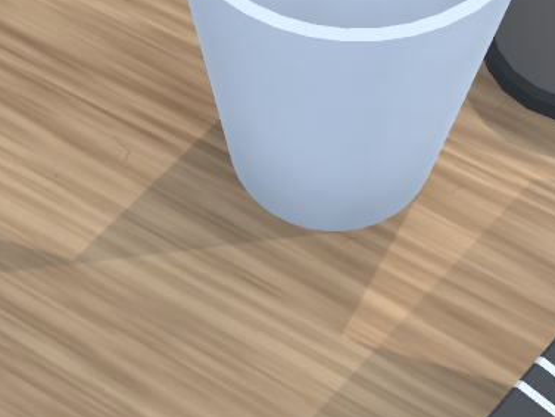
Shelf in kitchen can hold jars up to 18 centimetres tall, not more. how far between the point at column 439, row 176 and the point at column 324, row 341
Around 5.5 centimetres

